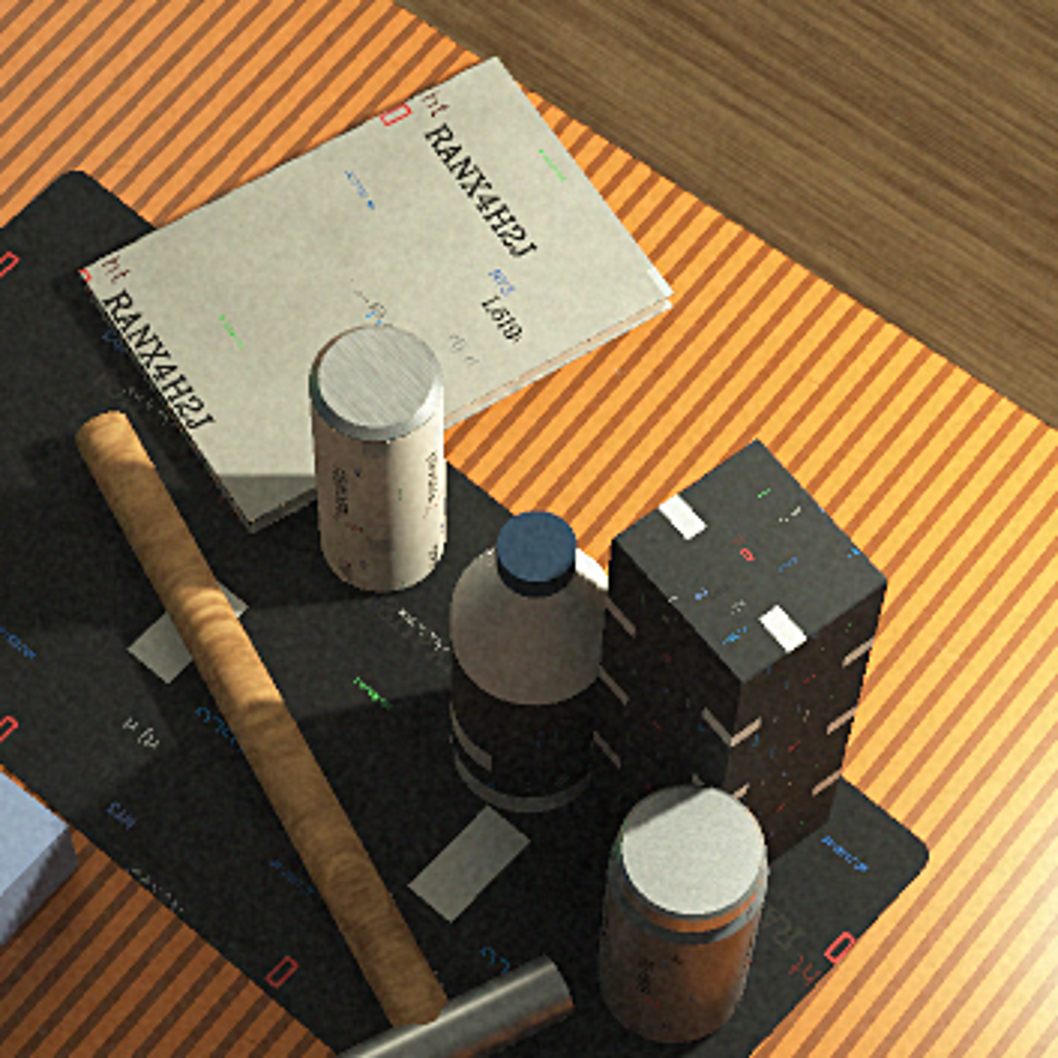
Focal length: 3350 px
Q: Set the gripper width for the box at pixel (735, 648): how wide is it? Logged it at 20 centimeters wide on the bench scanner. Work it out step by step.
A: True size = 20.0 cm, as given
There's nothing to calculate: the width is 20.0 cm.
